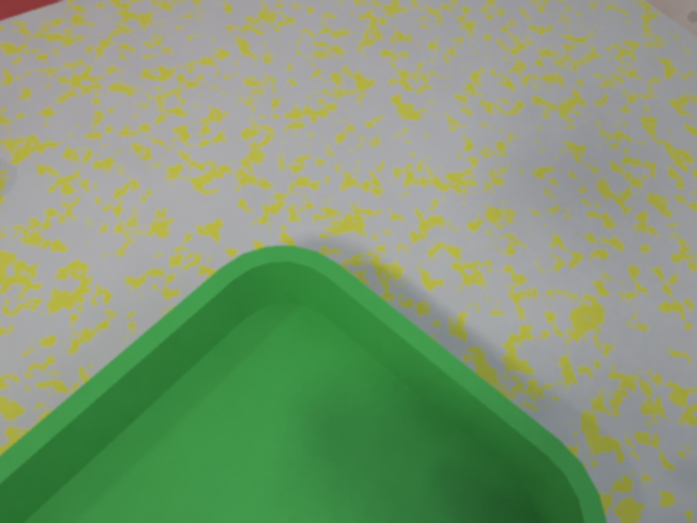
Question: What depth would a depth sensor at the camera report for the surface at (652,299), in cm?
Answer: The surface at (652,299) has a depth from the camera of 25.5 cm.

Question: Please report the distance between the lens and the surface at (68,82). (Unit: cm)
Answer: Measured from the camera, the surface at (68,82) is 30.2 cm away.

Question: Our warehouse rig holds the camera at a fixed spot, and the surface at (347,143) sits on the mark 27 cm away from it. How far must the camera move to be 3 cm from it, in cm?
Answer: It works out to 24 cm.

